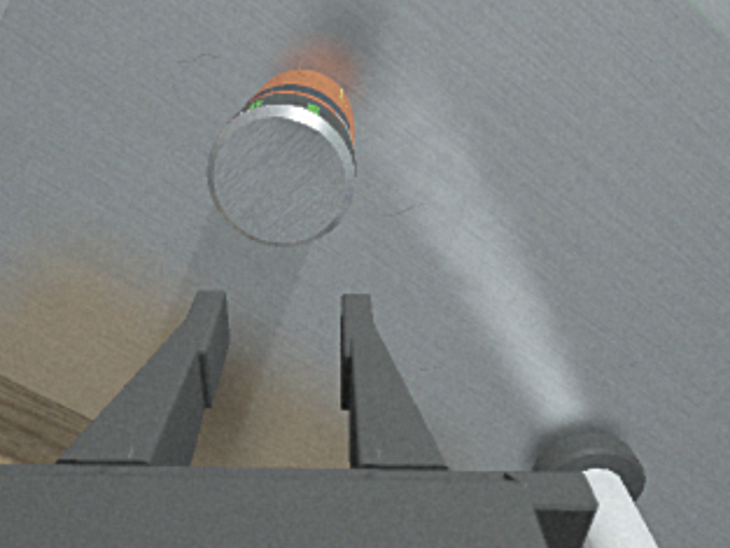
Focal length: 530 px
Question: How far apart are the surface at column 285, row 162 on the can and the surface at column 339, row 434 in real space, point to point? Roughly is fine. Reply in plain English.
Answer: Straight line: 30 centimetres.

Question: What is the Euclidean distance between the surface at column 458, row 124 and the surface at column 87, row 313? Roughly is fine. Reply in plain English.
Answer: approx 31 centimetres

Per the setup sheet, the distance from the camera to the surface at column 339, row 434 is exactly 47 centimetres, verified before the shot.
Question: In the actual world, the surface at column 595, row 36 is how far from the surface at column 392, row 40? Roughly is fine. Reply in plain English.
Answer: Straight line: 12 centimetres.

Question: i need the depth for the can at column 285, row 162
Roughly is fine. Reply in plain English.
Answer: The camera is 23 centimetres from the can at column 285, row 162.

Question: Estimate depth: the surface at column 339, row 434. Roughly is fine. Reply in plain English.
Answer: From what you told me, 47 centimetres.

